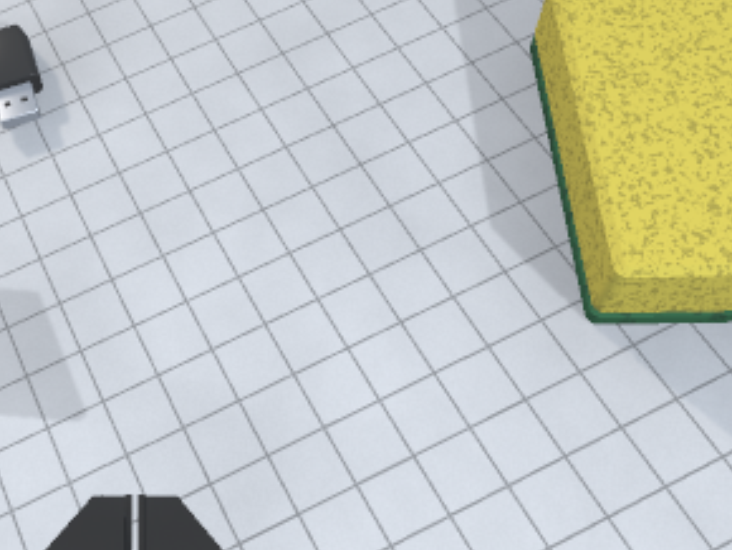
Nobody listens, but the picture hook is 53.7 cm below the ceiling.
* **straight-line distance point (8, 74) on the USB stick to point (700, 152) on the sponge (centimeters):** 19.1
